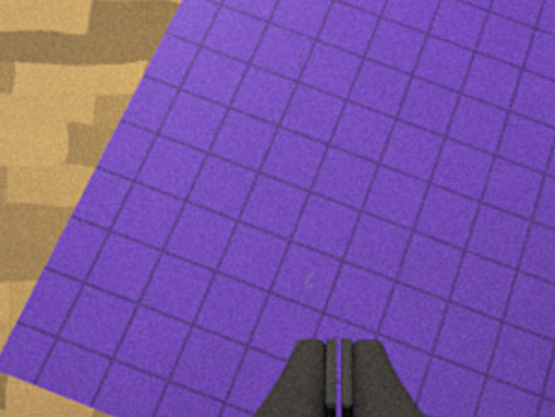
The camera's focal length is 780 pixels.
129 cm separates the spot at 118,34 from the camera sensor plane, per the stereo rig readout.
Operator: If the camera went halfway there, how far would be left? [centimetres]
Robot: 64.5
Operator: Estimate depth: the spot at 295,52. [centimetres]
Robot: 34.1
